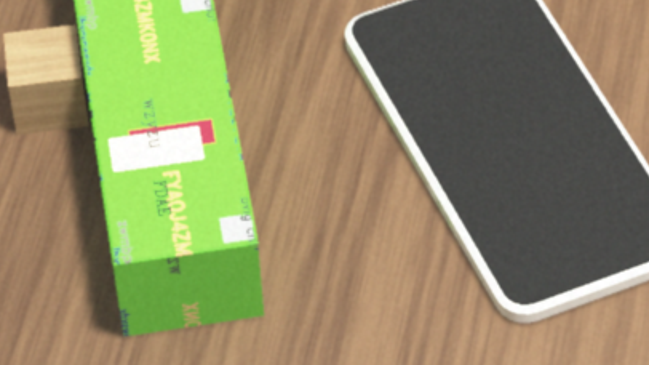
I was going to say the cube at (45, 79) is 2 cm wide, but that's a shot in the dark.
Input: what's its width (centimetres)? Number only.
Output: 2.6
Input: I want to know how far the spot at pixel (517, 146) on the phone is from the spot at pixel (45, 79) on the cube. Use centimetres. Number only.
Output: 16.4
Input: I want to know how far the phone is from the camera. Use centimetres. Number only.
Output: 105.4
